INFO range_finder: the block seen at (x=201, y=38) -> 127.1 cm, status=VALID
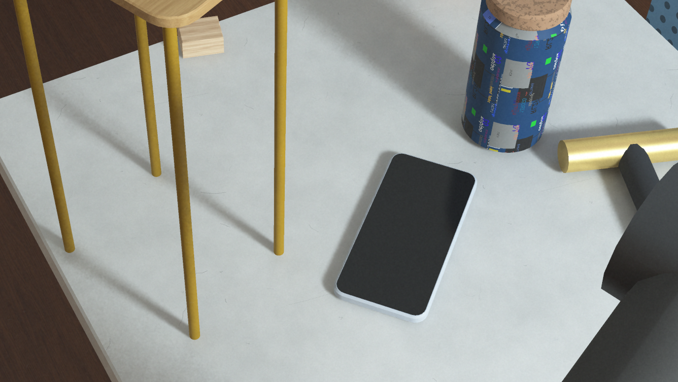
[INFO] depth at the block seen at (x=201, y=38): 127.1 cm
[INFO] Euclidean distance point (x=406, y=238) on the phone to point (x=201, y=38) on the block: 31.2 cm
